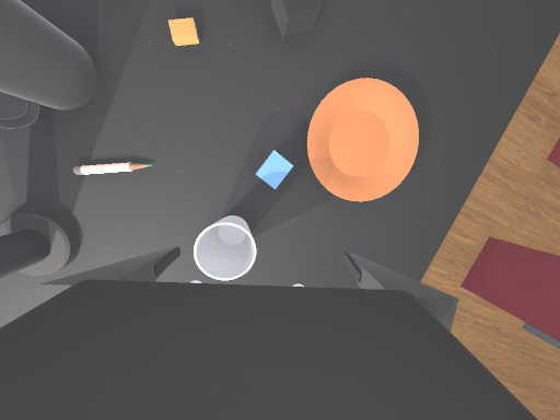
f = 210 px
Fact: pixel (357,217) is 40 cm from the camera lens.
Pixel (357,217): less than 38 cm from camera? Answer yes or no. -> No
